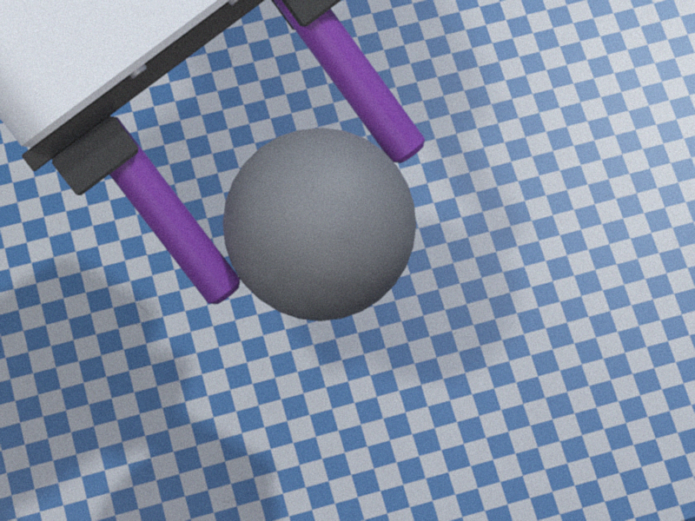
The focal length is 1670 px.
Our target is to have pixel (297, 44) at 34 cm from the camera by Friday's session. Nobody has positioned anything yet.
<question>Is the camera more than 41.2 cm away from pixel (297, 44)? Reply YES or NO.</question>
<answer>YES</answer>
